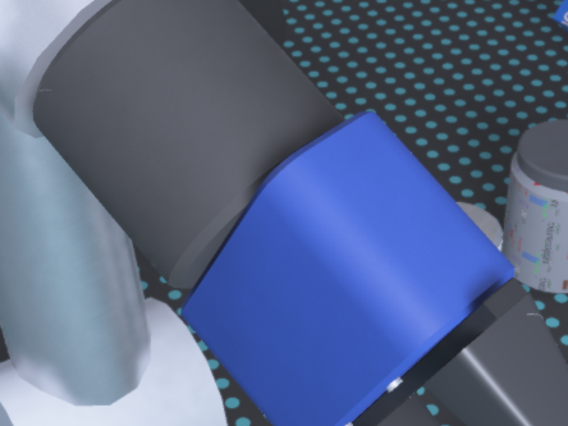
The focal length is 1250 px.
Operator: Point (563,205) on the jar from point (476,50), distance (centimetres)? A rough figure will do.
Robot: 40 centimeters
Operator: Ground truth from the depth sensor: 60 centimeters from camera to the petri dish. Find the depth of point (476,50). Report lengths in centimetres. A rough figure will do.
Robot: 131 centimeters
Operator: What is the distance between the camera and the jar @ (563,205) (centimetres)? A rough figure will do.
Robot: 95 centimeters
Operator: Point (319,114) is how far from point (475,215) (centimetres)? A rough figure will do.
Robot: 55 centimeters
